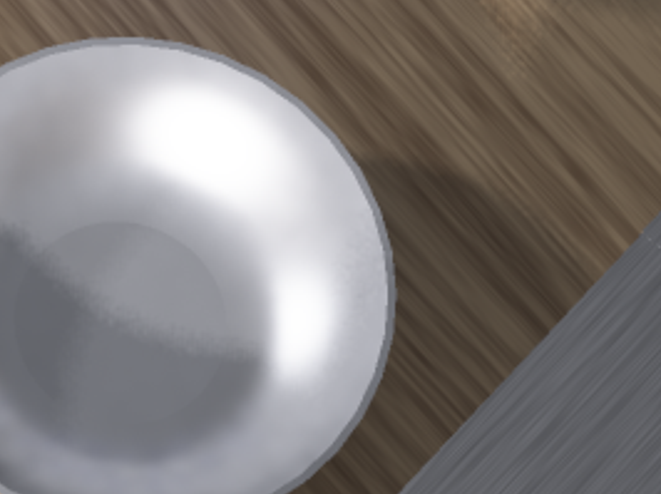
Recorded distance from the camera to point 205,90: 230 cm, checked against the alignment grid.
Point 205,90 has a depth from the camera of 230 cm.
